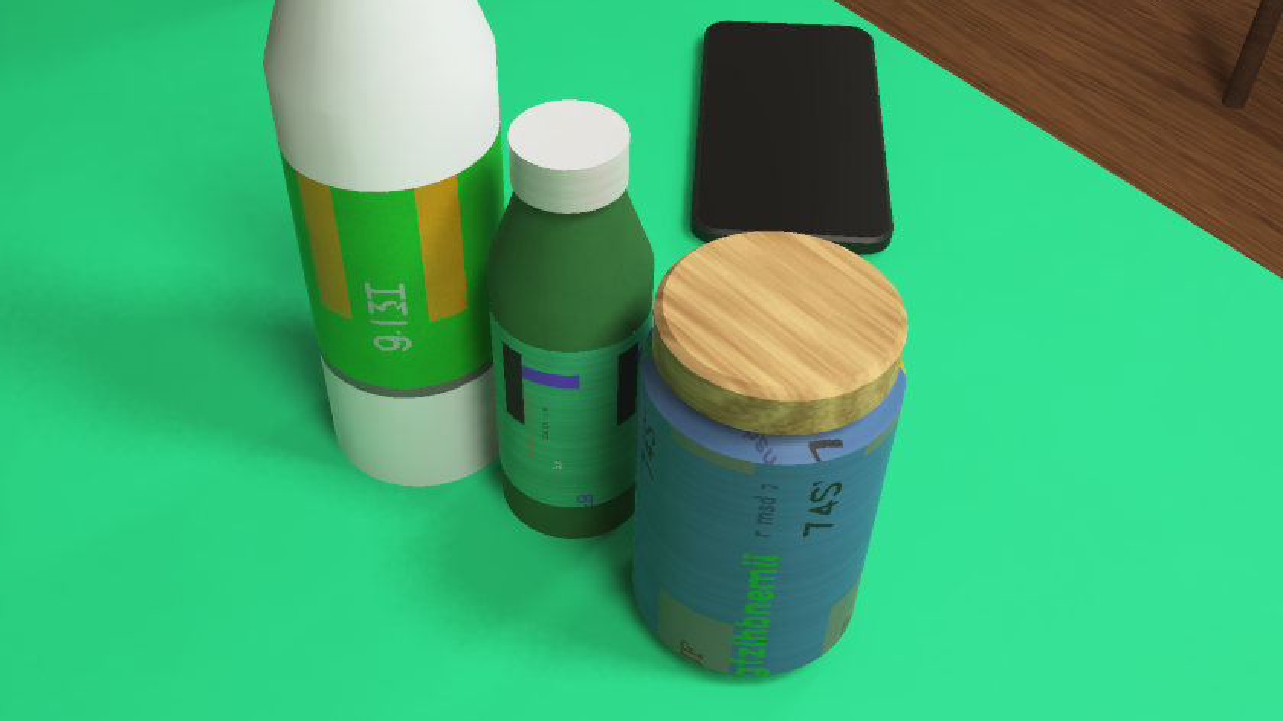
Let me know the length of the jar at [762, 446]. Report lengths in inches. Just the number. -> 4.7
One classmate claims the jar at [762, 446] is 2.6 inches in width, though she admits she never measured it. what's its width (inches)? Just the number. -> 2.4
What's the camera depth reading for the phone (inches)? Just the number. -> 20.9
